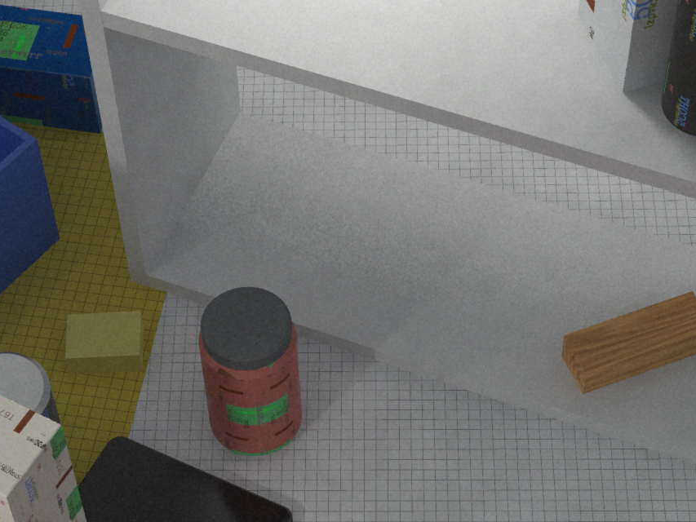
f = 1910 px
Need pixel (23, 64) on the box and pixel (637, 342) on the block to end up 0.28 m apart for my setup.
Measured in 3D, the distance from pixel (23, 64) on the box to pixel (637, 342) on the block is 0.529 m.
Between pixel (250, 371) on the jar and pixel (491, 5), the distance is 0.292 m.
